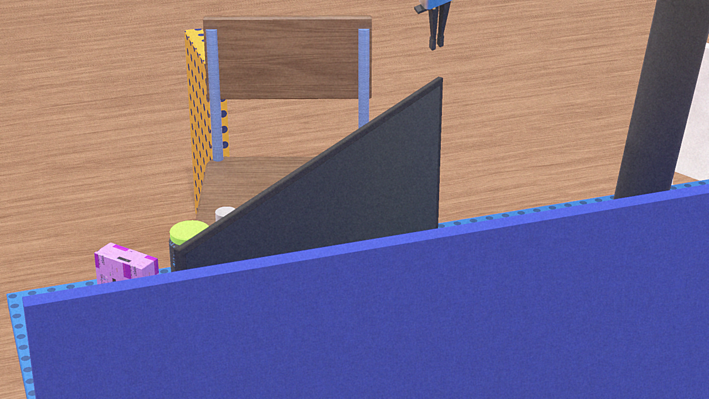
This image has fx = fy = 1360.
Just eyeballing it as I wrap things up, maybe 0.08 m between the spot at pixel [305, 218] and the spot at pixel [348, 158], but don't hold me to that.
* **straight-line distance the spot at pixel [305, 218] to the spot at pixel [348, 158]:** 0.11 m
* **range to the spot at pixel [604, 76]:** 5.24 m
